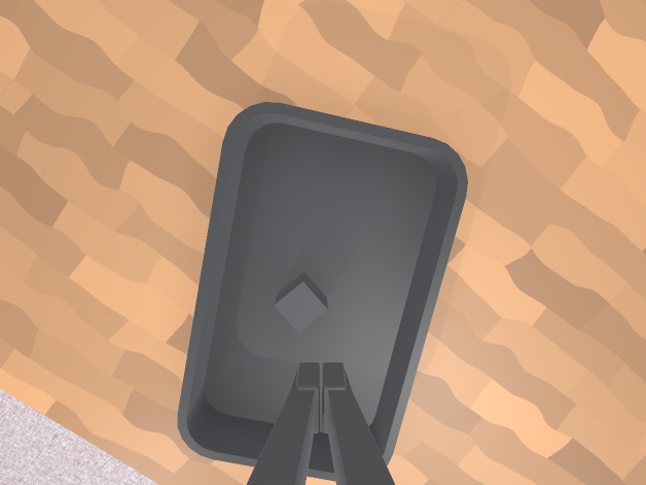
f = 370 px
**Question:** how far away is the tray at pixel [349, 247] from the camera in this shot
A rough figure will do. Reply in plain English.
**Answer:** It's 10 inches away.

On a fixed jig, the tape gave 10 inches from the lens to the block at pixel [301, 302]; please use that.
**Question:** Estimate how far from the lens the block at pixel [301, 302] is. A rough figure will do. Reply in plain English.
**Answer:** Using the given value, 10 inches.

